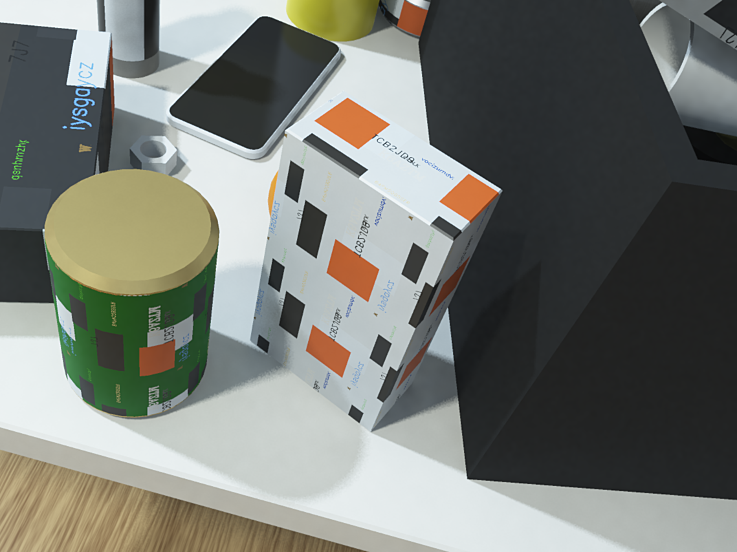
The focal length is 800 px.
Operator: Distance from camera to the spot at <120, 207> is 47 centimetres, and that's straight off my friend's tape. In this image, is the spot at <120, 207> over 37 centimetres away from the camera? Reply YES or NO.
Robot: YES
